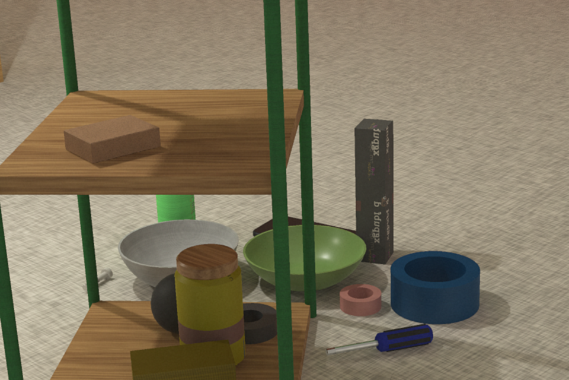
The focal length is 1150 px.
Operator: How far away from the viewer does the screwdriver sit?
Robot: It's 1.31 m away.
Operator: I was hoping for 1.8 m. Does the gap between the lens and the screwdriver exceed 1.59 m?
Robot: no
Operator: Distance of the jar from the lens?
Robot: 1.22 m.
